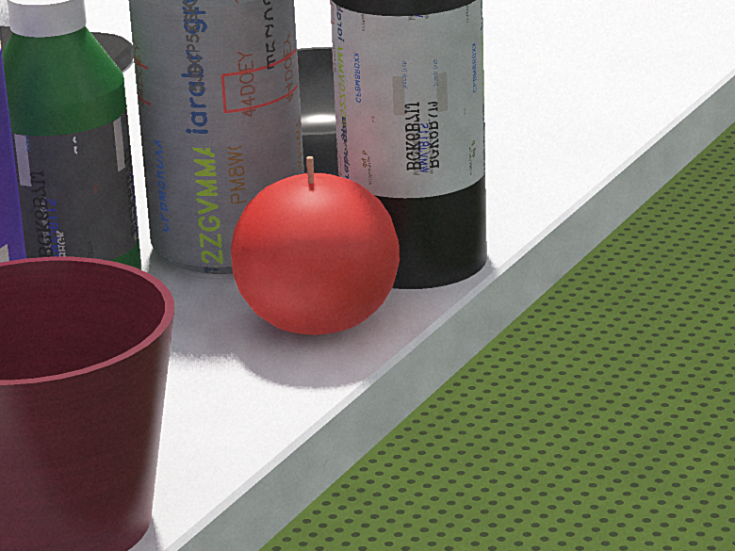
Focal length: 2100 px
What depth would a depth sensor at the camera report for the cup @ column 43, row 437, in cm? 63.1 cm
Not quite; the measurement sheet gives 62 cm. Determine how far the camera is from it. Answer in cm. 62 cm
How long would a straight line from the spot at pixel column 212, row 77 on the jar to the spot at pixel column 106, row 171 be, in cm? 5.6 cm
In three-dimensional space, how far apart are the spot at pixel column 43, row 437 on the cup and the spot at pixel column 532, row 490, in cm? 128.2 cm
